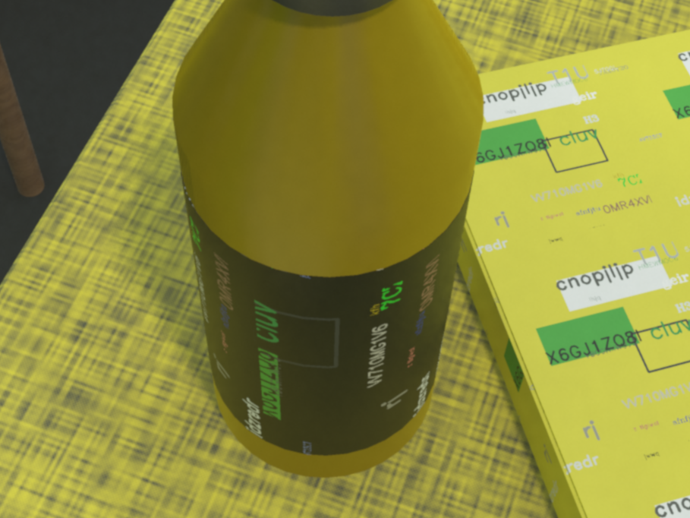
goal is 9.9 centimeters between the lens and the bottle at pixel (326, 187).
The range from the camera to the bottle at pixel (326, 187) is 21.8 centimeters.
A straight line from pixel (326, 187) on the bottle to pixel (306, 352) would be 5.6 centimeters long.
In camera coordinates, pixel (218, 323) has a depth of 27.7 centimeters.
